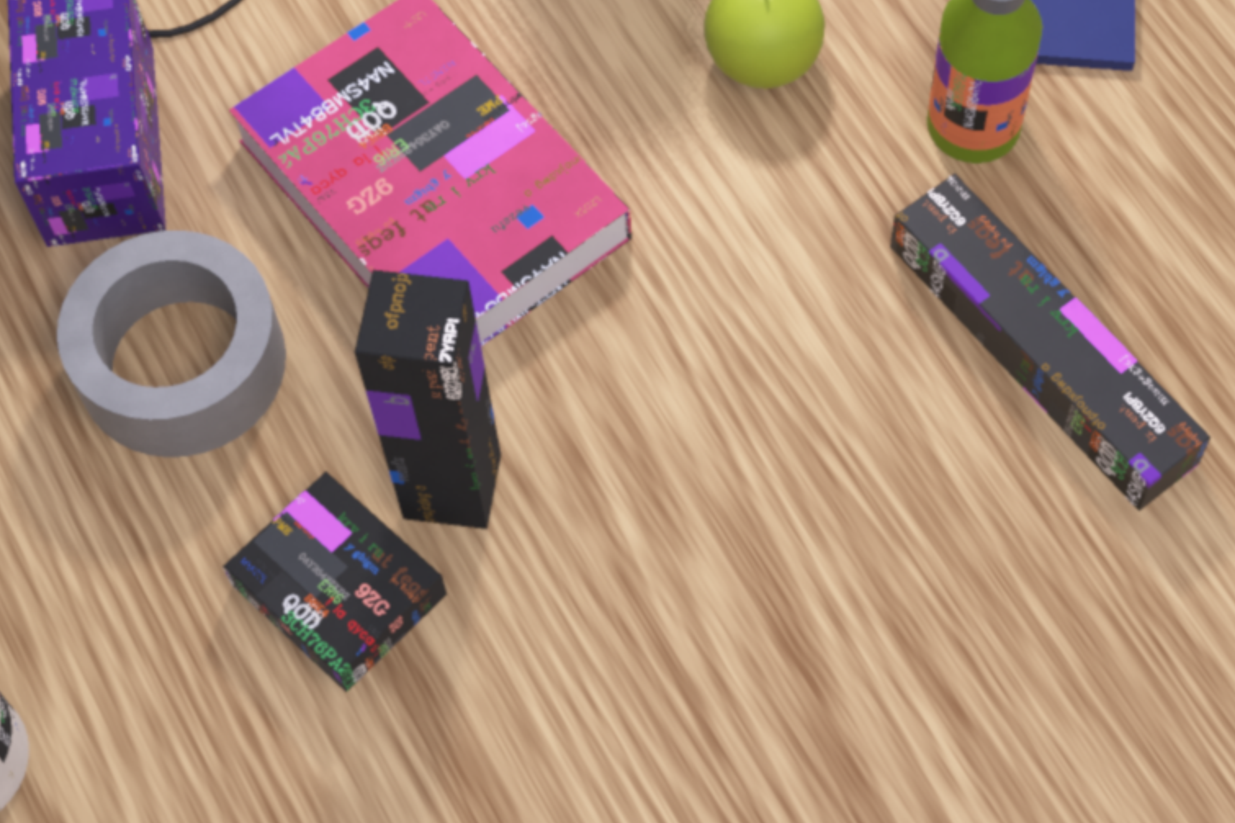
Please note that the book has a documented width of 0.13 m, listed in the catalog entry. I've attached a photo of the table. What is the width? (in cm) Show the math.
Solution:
Physical span = 13.0 cm (as stated)
Answer: 13.0 cm
